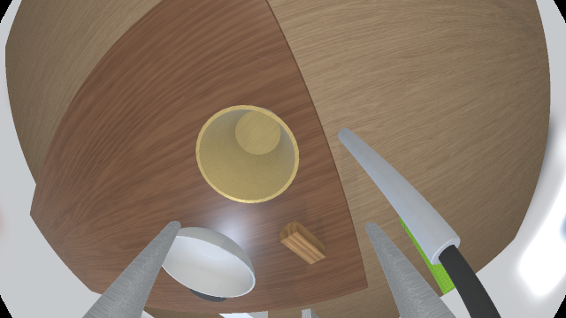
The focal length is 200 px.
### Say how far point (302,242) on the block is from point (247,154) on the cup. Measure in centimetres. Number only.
14.2

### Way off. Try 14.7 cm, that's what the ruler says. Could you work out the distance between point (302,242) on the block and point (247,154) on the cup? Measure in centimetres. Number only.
14.7

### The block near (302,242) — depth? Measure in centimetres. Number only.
26.1

